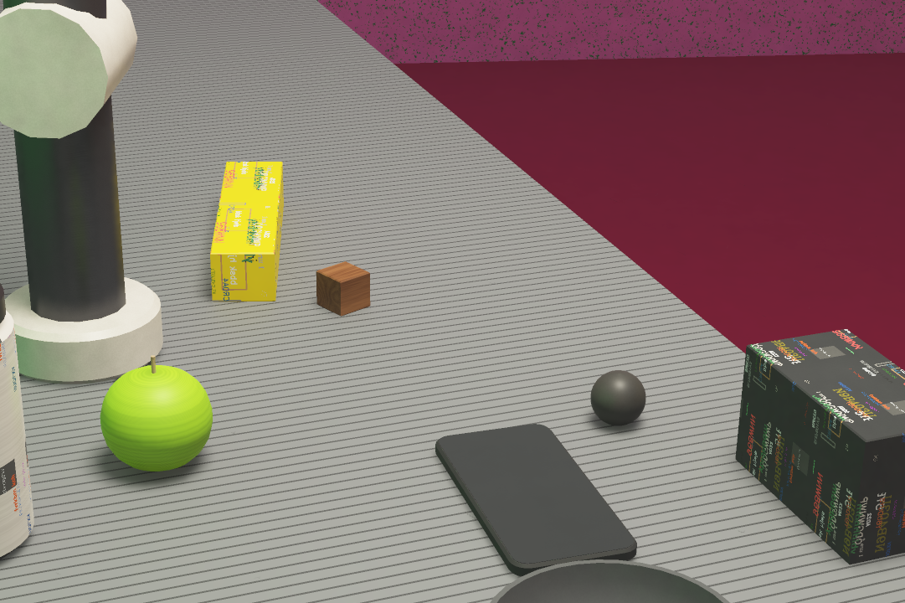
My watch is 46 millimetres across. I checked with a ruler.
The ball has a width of 33 millimetres.
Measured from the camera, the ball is 1054 millimetres away.
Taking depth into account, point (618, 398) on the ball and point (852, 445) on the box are 179 millimetres apart.
